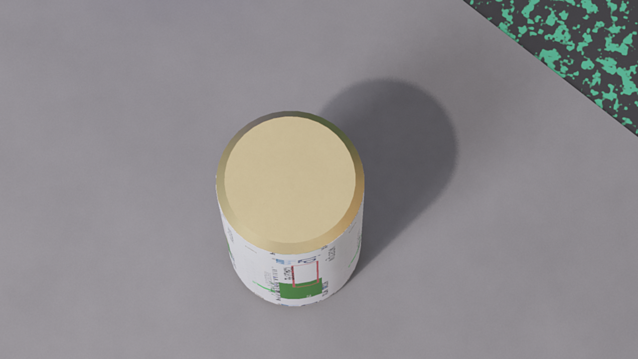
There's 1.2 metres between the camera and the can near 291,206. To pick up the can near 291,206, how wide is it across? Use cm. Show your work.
Depth: about 120.0 cm (as stated)
Endpoints: (220, 208), (363, 208)
Size in the image = 363 - 220 = 143 px
Focal length: about 1950 px
Actual size = depth * size in the image / focal length = 120.0 * 143 / 1950 = 8.8 cm
